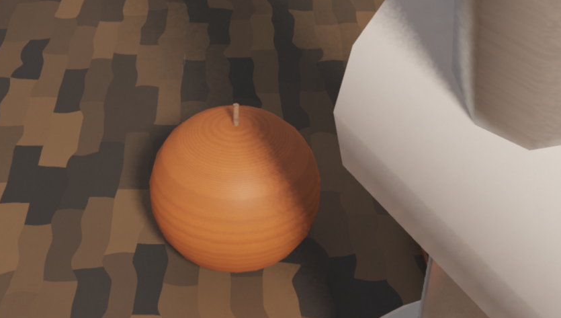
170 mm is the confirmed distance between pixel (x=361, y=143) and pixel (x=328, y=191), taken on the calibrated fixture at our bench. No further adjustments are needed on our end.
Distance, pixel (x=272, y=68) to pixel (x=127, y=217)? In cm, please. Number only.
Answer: 12.8
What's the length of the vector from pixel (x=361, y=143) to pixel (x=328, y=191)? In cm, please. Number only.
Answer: 17
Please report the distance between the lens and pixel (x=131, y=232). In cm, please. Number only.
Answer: 35.4
